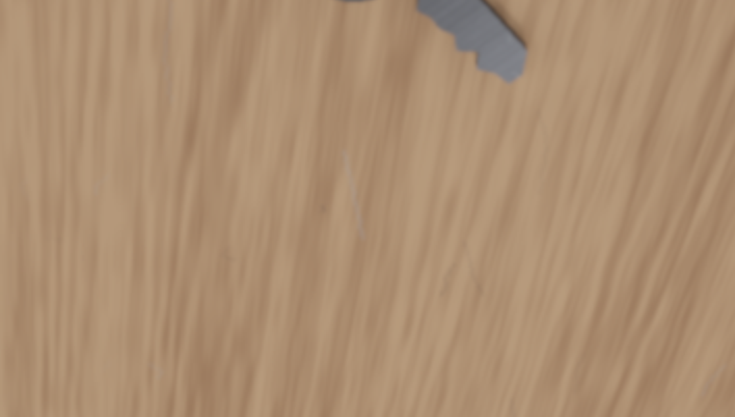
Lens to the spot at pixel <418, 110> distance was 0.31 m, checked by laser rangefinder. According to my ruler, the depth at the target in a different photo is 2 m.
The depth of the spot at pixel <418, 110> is 0.31 m.
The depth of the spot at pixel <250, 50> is 0.3 m.
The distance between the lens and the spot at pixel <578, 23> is 0.297 m.
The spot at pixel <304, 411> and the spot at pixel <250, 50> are 0.106 m apart.
